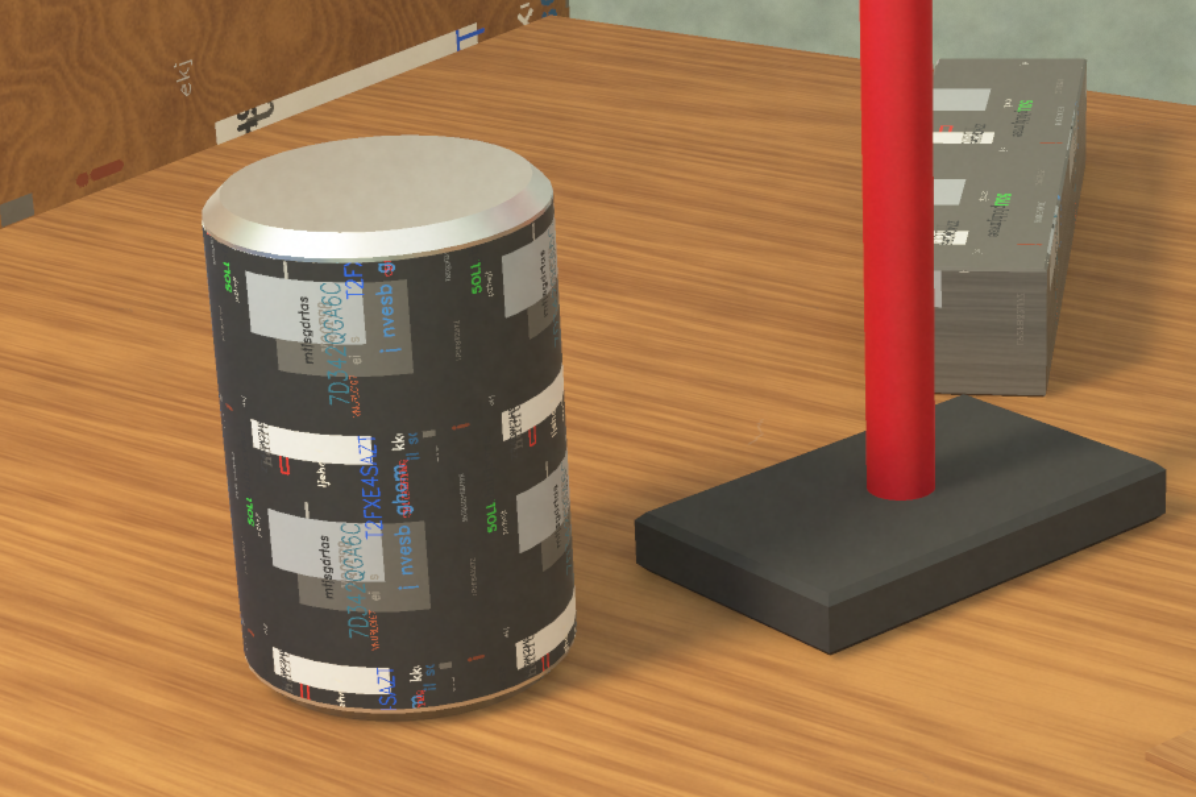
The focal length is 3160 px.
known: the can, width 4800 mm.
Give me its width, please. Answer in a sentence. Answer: It looks closer to 72 mm, so I'd double-check that 4800 mm.
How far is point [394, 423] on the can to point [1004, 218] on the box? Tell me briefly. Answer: ~262 mm
